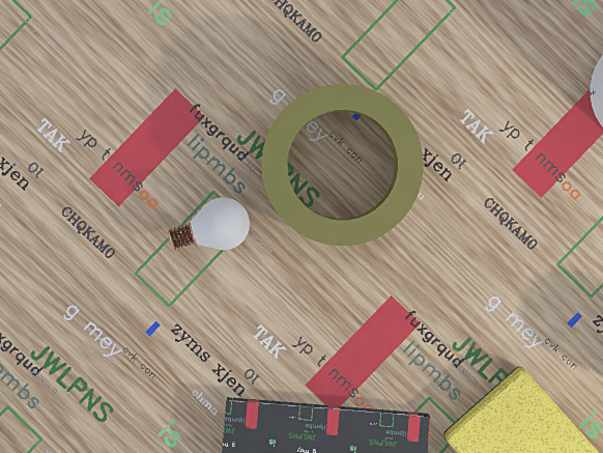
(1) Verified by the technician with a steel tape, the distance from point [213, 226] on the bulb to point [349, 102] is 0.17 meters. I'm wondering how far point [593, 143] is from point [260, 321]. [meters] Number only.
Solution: 0.36
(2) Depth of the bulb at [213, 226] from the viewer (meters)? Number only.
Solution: 1.87
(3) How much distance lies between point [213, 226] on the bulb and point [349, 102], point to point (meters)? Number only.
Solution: 0.17
